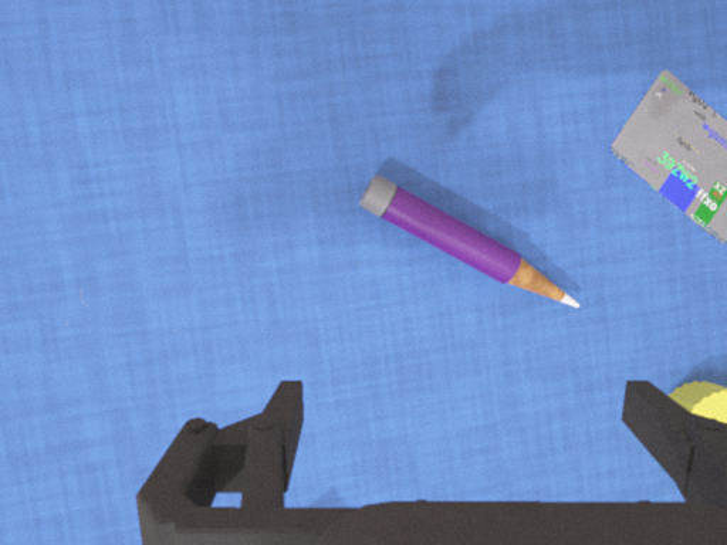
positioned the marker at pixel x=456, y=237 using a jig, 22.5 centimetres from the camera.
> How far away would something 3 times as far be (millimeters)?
675 mm
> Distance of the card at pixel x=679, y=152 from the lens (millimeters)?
approx. 253 mm
